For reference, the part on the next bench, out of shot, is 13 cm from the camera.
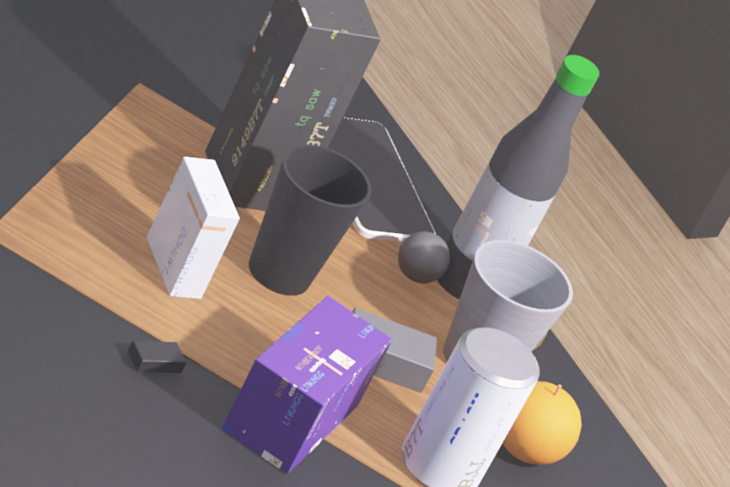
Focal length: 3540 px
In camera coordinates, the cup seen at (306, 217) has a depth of 278 cm.
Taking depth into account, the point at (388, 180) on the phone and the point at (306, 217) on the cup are 24 cm apart.
